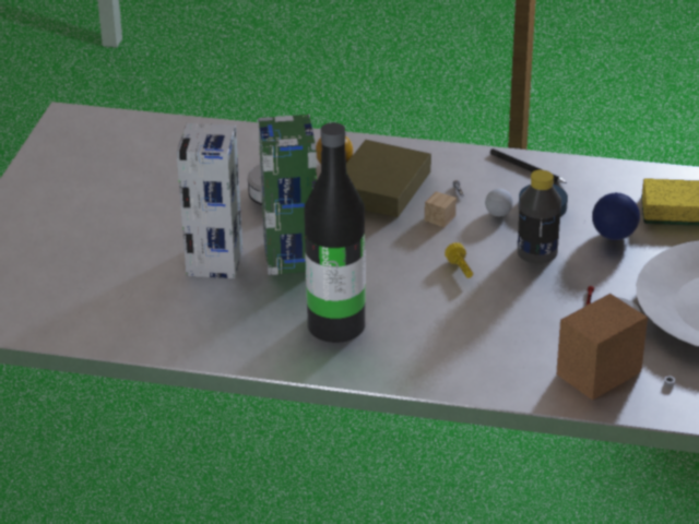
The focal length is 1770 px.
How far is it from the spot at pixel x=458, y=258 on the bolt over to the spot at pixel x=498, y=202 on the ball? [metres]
0.13

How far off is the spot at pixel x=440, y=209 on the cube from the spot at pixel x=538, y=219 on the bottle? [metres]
0.16

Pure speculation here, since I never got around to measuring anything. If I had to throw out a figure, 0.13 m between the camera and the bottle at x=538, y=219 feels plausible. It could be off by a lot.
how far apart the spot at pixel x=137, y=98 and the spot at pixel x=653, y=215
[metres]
2.15

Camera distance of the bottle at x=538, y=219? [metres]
2.39

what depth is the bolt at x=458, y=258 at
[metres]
2.41

